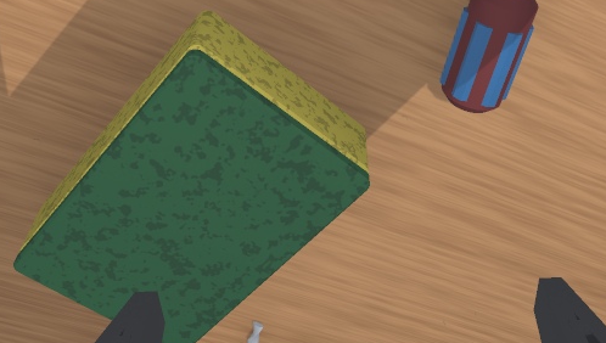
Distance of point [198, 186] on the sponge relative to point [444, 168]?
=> 97 mm.
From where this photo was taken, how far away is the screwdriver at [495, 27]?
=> 227 mm.
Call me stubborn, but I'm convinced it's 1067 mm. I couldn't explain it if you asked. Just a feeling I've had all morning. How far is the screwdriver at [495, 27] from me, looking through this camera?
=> 227 mm.
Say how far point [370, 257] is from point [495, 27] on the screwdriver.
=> 120 mm.
